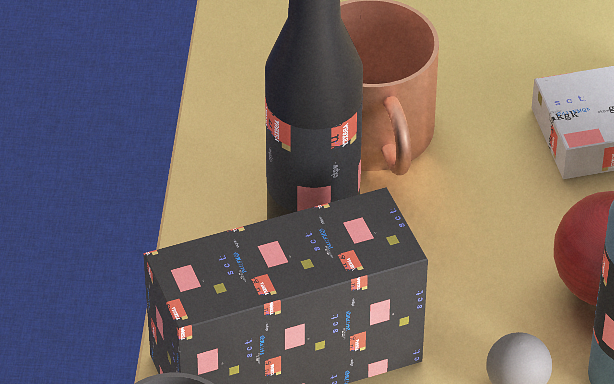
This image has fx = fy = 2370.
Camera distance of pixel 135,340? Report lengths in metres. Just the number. 2.3
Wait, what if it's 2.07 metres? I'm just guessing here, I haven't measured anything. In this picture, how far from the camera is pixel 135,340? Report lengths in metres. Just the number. 2.3
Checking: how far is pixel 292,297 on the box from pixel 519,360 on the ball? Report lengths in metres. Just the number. 0.15
